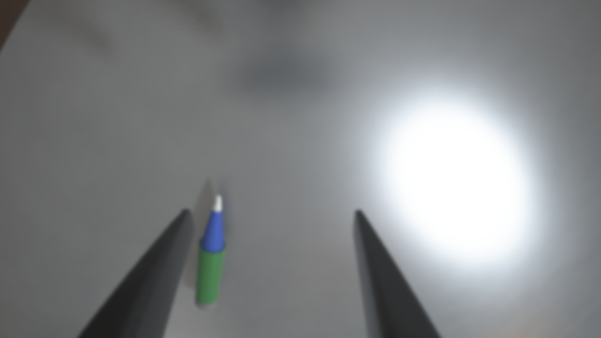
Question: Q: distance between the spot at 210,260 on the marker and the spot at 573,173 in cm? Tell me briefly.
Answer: 25cm

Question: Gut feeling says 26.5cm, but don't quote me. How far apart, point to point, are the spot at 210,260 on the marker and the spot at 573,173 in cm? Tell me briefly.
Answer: ~25cm

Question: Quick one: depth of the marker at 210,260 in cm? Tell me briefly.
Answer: Looks like 18.5cm.

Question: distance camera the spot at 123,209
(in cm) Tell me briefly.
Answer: That's 18.7cm.

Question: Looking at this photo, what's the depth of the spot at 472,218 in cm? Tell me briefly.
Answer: I'd say 19.4cm.

